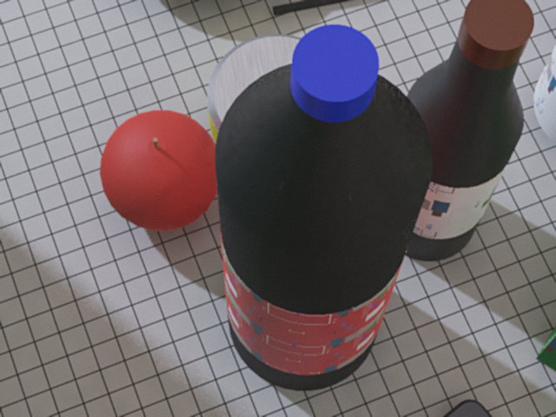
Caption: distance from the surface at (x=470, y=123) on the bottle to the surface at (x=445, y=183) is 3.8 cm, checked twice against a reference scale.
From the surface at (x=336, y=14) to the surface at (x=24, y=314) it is 20.5 cm.
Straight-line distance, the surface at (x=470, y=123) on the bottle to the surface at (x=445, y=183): 3.8 cm.
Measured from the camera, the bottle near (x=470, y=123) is 41.7 cm away.
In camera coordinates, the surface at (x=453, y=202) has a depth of 46.4 cm.
